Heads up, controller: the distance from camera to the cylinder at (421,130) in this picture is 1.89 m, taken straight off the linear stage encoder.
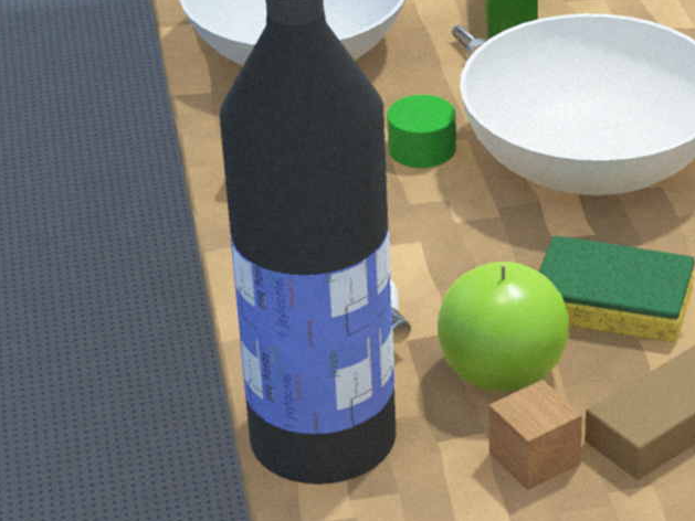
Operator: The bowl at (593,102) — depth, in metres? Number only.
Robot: 1.96
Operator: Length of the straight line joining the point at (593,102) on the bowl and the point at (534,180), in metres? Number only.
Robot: 0.17
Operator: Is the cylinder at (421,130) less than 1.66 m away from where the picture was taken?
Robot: no
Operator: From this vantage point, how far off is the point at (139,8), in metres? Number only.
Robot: 3.87
